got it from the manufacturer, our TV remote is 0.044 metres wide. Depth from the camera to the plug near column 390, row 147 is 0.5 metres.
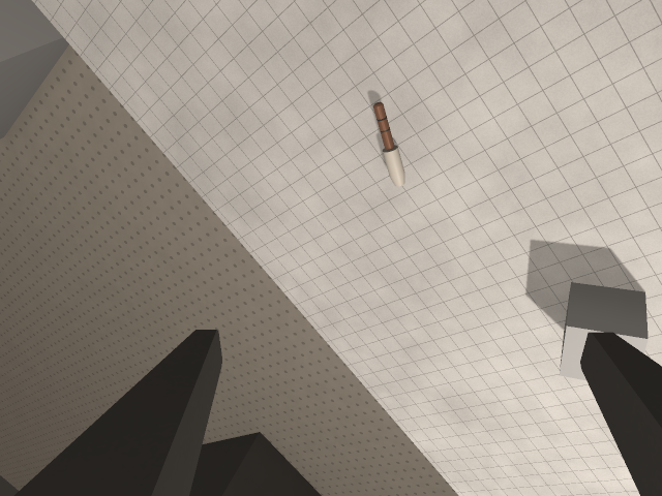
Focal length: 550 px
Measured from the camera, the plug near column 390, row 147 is 0.5 metres away.
